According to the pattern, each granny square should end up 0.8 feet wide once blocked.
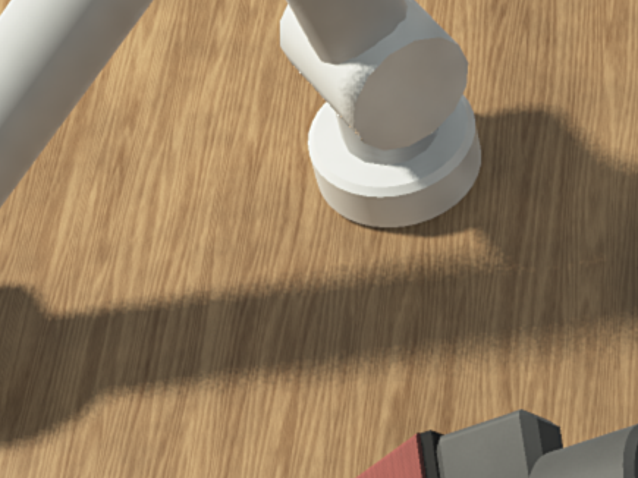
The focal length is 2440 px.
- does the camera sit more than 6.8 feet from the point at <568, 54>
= No
